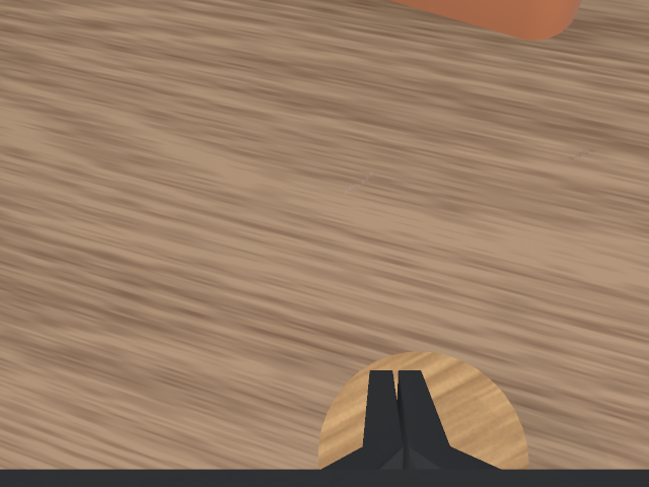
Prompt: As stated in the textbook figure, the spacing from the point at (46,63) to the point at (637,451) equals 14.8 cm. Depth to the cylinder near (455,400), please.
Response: 9.7 cm

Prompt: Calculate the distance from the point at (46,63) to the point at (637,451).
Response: 14.8 cm

